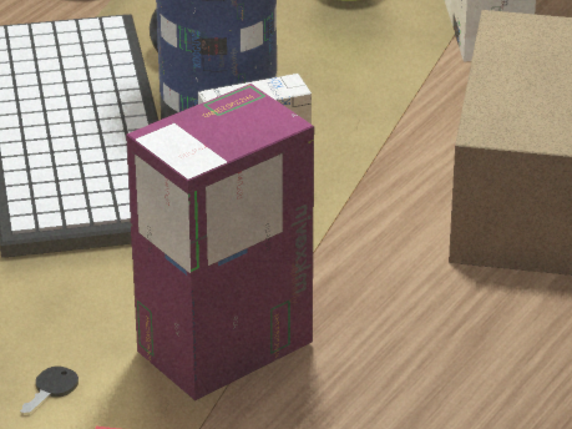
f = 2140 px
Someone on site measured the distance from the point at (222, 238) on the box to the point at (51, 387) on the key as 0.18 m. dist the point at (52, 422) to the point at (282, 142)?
I get 0.26 m.

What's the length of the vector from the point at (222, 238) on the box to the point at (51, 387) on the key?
It comes to 0.18 m.

